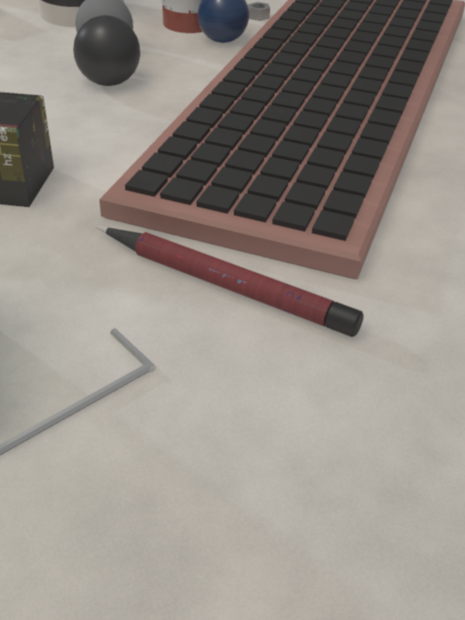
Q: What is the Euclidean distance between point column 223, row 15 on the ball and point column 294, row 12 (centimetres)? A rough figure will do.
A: Looks like 6 cm.
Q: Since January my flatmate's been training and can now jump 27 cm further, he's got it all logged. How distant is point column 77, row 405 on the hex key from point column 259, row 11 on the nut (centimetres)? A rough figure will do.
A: Just about 41 cm.
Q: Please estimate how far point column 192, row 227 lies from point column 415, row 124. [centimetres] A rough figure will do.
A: Somewhere around 16 cm.
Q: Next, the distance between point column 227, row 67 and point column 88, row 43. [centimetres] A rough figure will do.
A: I'd say 9 cm.
